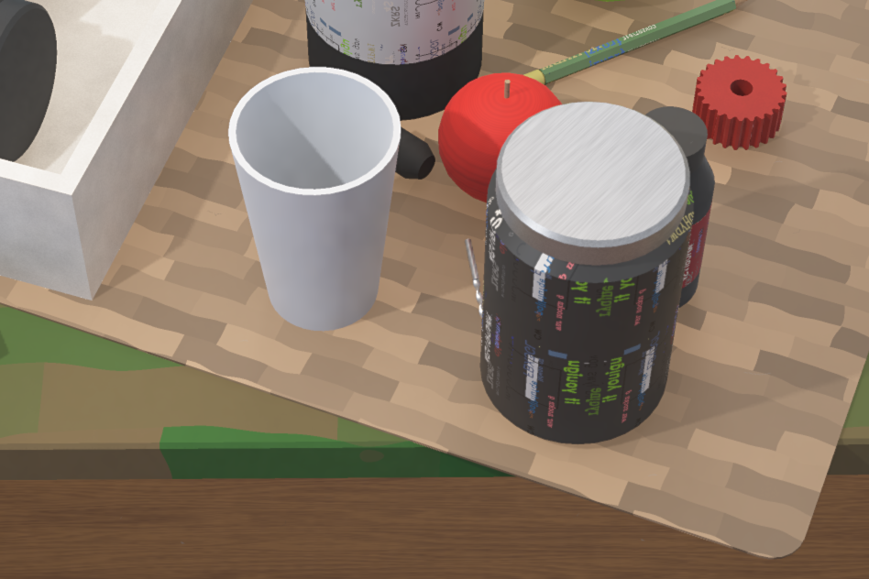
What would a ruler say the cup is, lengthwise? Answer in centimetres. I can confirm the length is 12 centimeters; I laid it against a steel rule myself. 12 centimeters
